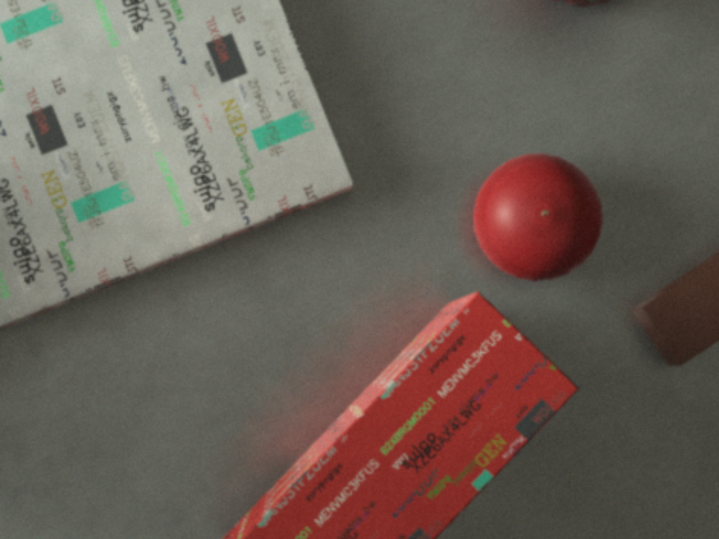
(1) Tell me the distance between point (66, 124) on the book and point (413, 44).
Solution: About 182 mm.
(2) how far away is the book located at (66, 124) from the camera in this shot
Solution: About 1190 mm.
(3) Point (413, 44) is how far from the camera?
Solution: About 1226 mm.
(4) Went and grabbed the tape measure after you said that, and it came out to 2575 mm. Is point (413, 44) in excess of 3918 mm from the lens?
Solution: No.
